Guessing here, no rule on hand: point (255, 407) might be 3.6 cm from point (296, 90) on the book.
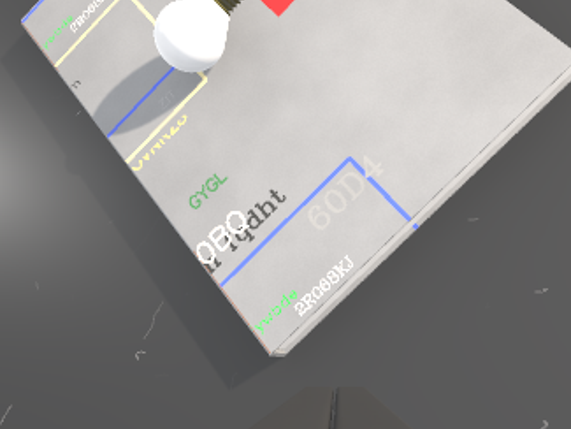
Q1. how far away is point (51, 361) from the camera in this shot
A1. The depth is 29.2 cm.

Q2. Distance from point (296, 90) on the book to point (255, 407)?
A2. 13.2 cm

